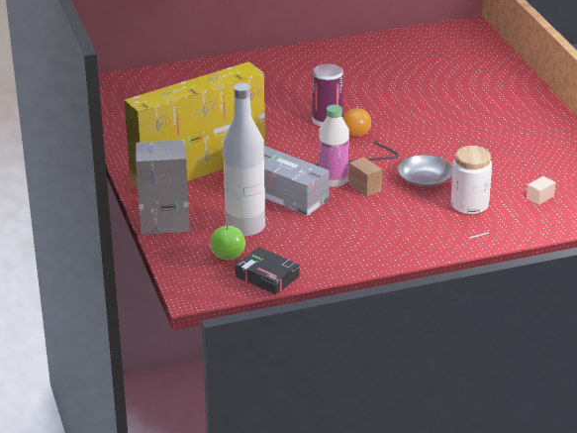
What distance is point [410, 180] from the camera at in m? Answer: 3.16 m.
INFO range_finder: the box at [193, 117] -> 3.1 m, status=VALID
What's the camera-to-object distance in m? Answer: Based on your figure, 3.1 m.
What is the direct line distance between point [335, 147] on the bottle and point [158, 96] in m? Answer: It comes to 0.35 m.
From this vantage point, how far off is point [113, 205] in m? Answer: 3.74 m.
